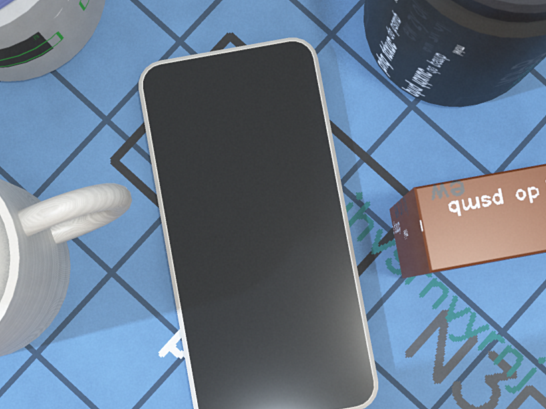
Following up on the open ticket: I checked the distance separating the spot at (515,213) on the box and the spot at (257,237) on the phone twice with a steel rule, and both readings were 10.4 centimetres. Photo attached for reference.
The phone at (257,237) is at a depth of 39.4 centimetres.
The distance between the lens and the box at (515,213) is 32.3 centimetres.
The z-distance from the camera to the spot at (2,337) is 34.1 centimetres.
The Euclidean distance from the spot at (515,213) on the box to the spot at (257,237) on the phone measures 10.4 centimetres.
